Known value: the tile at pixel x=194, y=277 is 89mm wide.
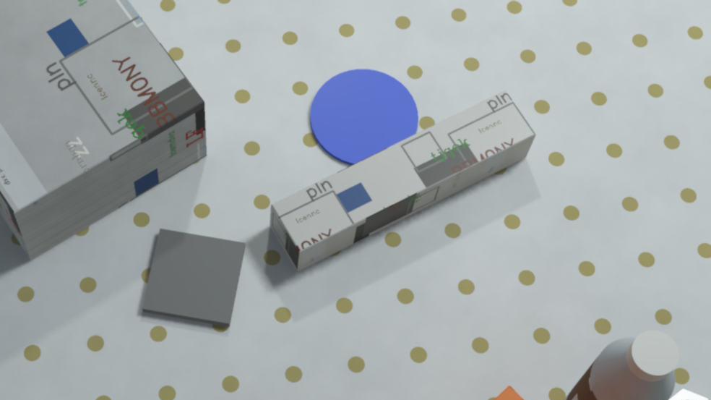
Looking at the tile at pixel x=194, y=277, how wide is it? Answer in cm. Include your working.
True span ≈ 8.9 cm (given)
No estimate is needed, so the answer is 8.9 cm.
